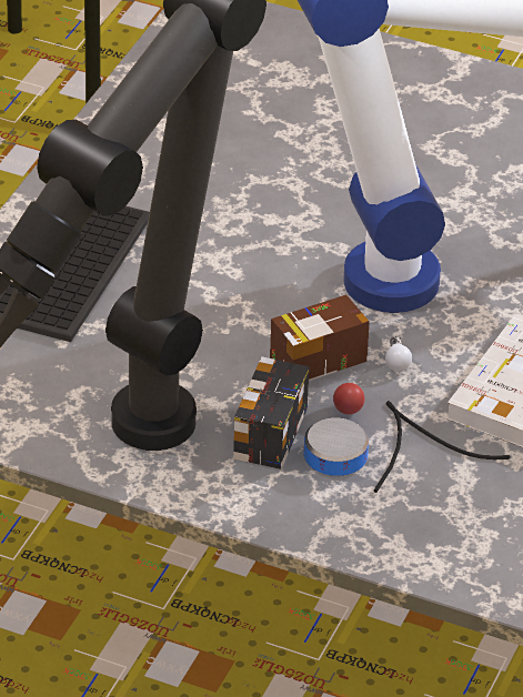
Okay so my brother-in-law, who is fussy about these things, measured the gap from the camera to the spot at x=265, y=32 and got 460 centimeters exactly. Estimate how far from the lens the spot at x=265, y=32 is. 460 centimeters.
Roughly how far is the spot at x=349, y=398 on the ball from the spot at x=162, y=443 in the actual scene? Roughly 25 centimeters.
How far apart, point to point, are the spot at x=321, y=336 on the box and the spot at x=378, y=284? Roughly 18 centimeters.
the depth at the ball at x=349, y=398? Roughly 391 centimeters.
